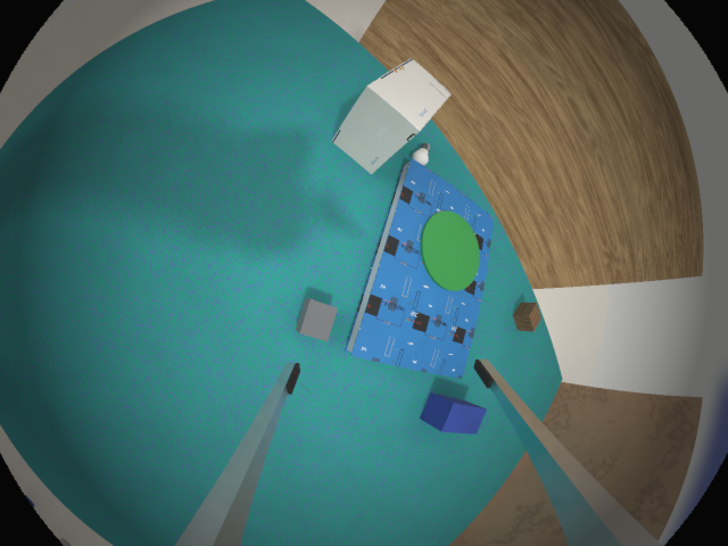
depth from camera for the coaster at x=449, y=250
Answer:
26.1 cm, roughly.
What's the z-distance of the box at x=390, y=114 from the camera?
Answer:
The depth is 17.3 cm.
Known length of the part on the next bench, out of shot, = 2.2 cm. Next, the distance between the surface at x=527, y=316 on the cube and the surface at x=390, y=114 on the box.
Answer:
~32.4 cm
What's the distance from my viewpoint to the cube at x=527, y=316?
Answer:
31.5 cm or so.
